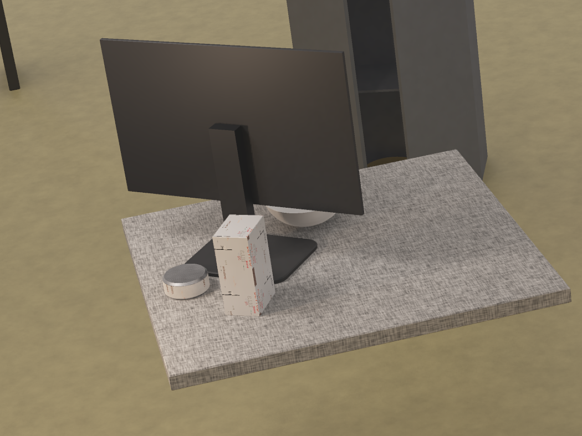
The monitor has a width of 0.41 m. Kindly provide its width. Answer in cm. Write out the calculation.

Real size = 41.0 cm (from the question)
There's nothing to calculate: the width is 41.0 cm.
